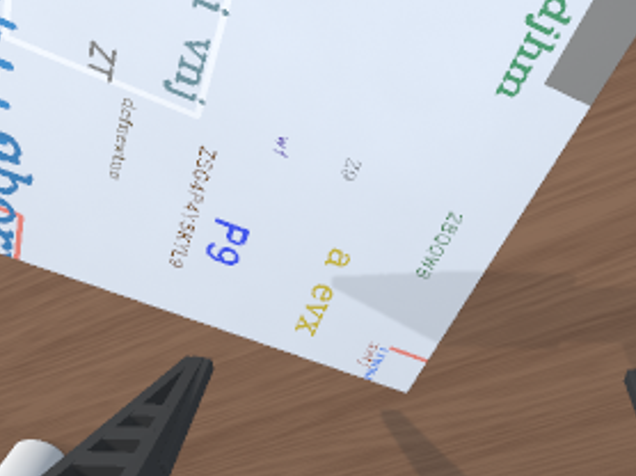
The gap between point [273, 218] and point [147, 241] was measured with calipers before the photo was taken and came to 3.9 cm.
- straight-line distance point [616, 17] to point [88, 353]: 18.9 cm.
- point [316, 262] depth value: 17 cm.
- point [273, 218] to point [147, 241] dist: 3.9 cm.
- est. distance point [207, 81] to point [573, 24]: 8.9 cm.
